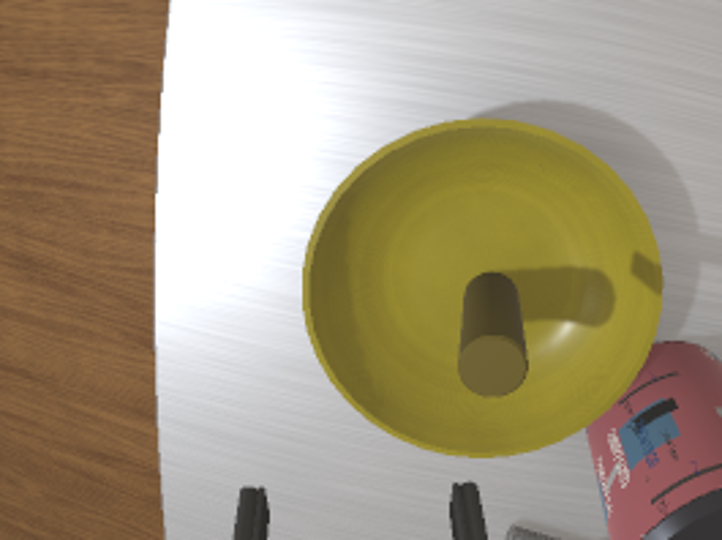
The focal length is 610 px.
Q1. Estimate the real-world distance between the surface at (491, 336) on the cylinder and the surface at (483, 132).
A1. 72mm

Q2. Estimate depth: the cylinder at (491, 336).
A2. 192mm

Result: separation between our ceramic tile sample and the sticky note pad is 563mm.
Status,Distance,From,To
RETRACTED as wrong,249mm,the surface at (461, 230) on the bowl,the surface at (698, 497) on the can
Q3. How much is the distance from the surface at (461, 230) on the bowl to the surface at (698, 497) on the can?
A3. 139mm

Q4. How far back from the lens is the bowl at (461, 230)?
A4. 247mm

